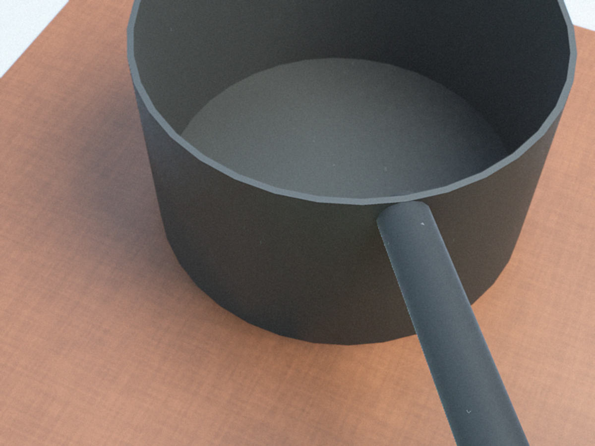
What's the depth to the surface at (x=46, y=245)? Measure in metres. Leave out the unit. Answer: 0.531
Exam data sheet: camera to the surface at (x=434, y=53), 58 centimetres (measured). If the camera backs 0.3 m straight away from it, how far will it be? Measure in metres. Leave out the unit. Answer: 0.88
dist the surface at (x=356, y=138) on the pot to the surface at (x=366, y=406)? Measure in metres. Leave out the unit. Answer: 0.16
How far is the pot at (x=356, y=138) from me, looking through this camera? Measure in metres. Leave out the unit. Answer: 0.568
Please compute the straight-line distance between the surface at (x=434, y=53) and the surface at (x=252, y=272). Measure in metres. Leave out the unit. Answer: 0.193
